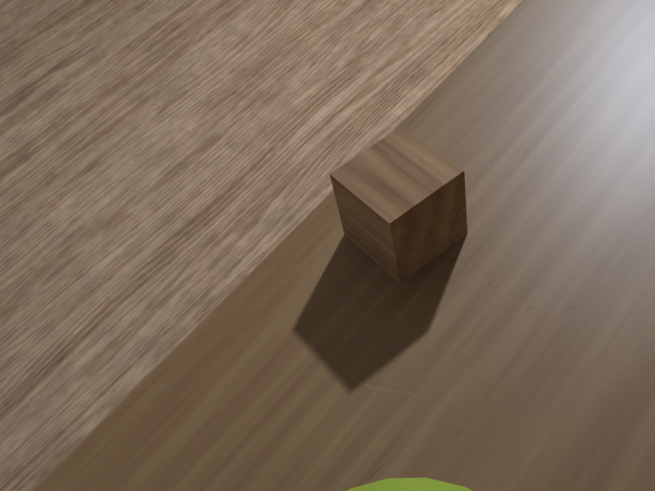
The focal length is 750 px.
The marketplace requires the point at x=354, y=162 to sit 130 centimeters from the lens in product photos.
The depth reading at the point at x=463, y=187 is 21.8 centimeters.
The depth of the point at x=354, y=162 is 22.3 centimeters.
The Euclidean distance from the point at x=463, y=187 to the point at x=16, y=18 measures 208 centimeters.
